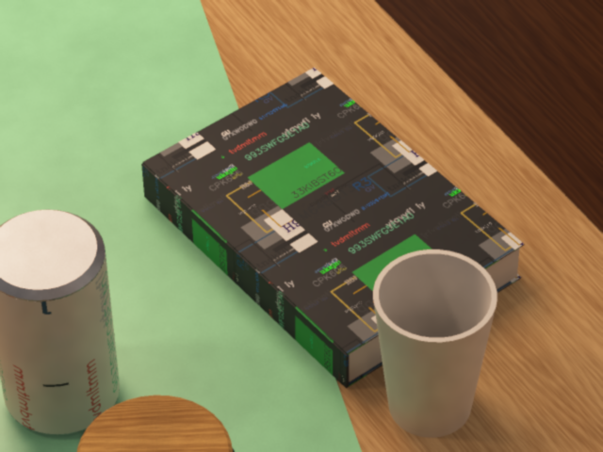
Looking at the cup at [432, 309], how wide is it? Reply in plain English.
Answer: Something like 0.06 m.
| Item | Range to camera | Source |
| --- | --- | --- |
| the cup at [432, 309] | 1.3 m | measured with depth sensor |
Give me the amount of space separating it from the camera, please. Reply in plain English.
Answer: It's 1.3 m.
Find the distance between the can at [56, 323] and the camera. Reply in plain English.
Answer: That's 1.23 m.
